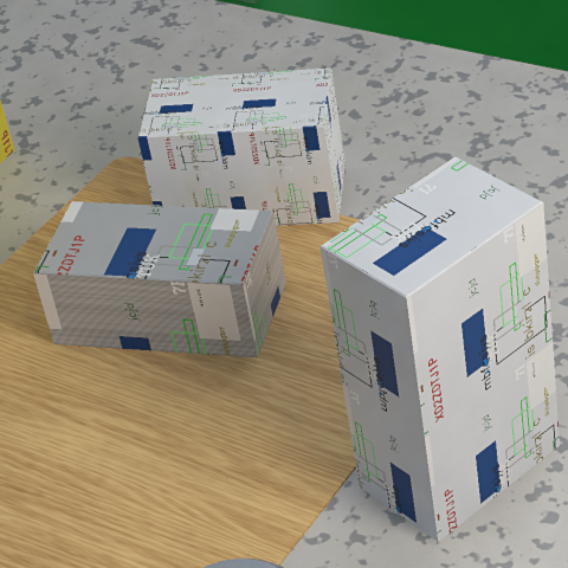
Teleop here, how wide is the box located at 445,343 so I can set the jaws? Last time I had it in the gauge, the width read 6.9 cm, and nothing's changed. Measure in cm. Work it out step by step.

Physical size ≈ 6.9 cm, as given
There's nothing to calculate: the width is 6.9 cm.
